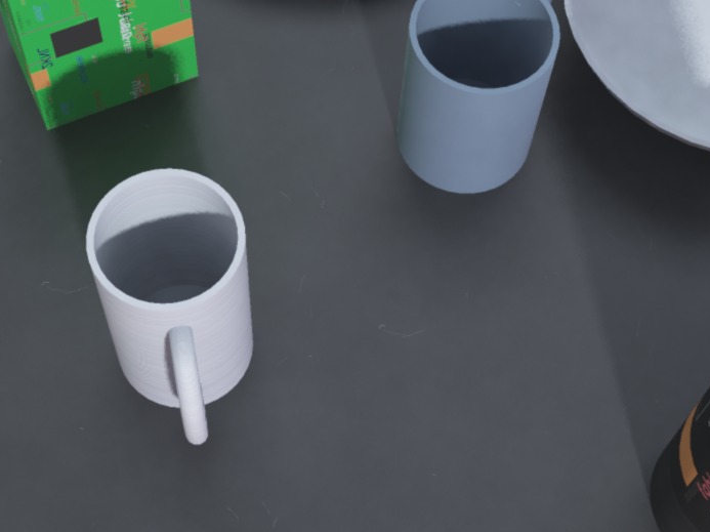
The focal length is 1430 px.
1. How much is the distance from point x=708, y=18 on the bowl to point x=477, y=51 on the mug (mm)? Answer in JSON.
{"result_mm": 140}
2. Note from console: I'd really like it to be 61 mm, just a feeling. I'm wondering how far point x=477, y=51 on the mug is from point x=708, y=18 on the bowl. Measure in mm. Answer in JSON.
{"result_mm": 140}
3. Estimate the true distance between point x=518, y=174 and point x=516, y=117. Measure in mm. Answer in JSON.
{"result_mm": 69}
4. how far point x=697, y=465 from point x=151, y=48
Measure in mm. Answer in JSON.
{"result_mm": 337}
